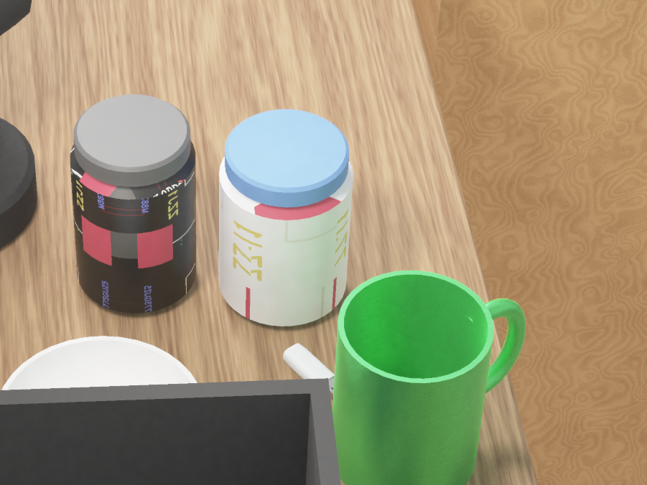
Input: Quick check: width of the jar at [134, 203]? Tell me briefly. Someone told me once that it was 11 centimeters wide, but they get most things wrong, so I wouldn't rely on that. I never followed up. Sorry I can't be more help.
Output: Somewhere near 7 centimeters.
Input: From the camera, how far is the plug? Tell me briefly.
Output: 120.6 centimeters from the camera.
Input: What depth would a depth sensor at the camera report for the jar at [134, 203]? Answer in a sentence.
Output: It's roughly 117.8 centimeters from the lens.
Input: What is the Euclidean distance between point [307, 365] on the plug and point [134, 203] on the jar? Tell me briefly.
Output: 13.7 centimeters or so.
